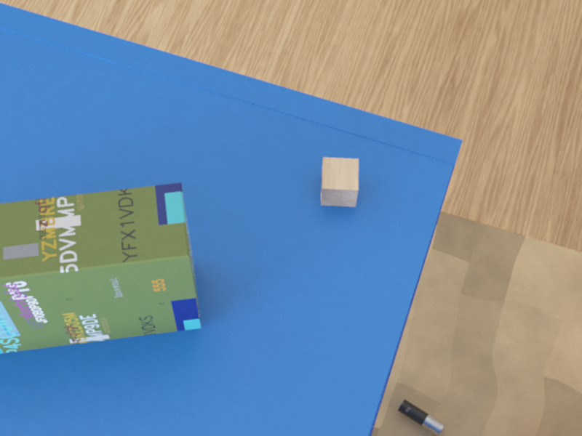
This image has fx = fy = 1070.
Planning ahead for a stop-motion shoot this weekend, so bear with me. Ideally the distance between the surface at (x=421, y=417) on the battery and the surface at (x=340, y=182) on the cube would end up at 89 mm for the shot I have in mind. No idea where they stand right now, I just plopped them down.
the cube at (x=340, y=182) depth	564 mm
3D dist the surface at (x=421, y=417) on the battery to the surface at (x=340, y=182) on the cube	620 mm
